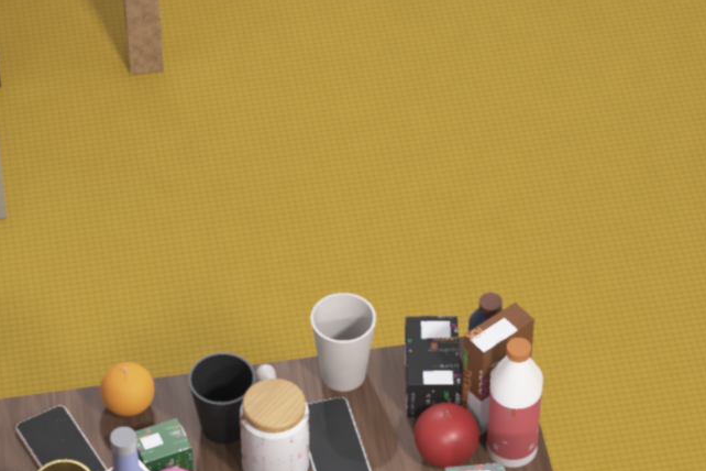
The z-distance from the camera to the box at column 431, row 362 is 377 cm.
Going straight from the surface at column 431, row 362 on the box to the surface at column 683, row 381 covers 136 cm.
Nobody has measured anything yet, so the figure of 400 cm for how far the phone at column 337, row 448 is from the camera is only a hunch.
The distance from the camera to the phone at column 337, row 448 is 376 cm.
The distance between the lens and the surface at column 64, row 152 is 541 cm.
